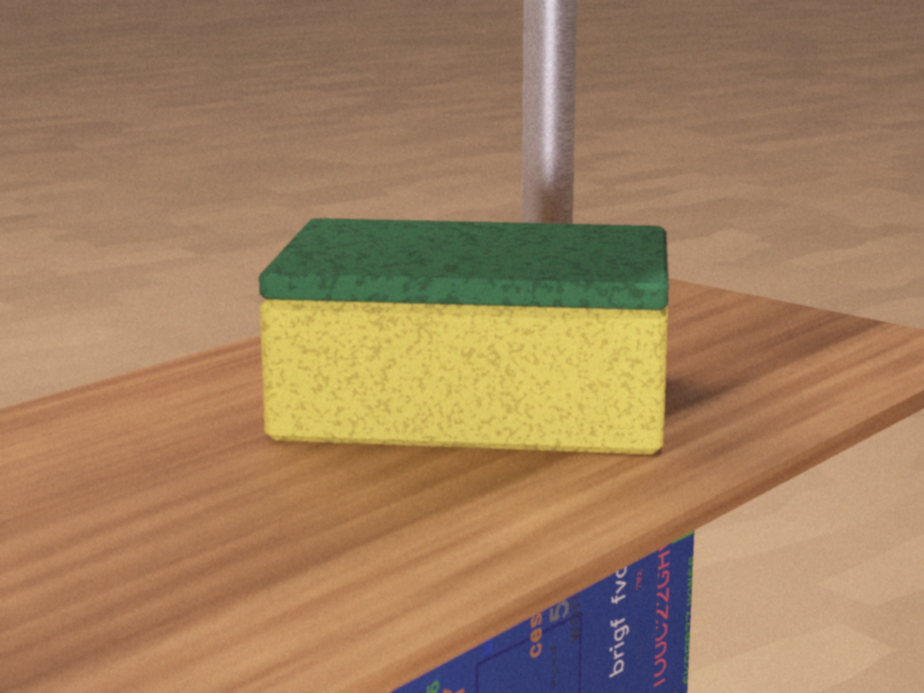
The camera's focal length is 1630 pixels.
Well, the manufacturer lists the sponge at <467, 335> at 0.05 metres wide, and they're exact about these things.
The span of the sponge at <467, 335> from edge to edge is 0.05 metres.
